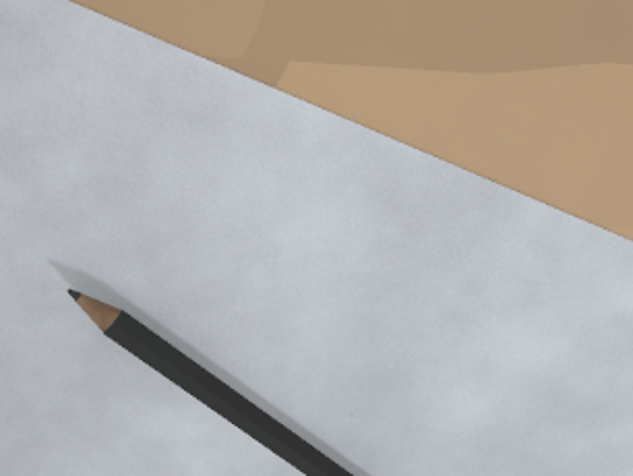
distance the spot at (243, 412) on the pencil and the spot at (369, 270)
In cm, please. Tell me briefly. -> approx 6.4 centimeters
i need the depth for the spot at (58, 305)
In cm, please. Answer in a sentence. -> The camera is 21.6 centimeters from the spot at (58, 305).
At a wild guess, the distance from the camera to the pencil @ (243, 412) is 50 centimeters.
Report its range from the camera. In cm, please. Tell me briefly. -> 22.1 centimeters, roughly.
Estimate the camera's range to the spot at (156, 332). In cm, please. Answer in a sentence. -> I'd say 21.9 centimeters.
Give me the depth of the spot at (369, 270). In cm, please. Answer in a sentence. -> I'd estimate 20.8 centimeters.
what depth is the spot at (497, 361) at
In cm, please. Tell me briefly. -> Looks like 22.2 centimeters.
